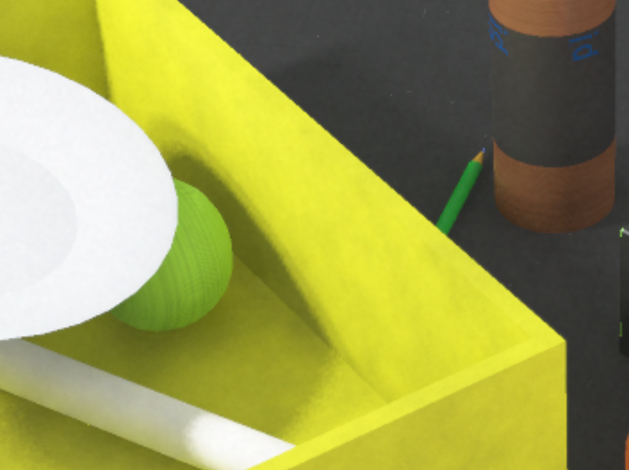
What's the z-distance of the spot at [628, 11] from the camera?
151.6 centimetres
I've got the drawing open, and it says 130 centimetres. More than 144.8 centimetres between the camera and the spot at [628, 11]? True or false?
False
